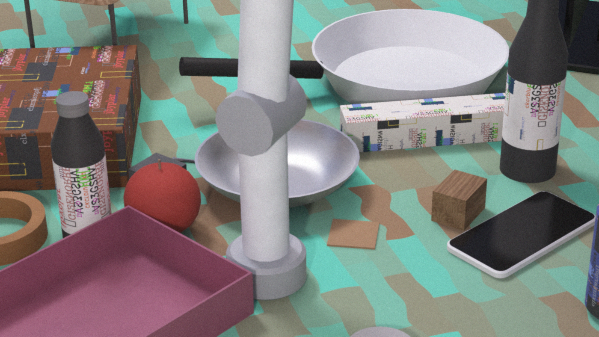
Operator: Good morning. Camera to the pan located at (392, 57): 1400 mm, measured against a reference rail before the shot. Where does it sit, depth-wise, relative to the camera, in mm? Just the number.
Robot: 1400
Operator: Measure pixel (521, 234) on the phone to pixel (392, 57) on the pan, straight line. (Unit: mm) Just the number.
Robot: 394
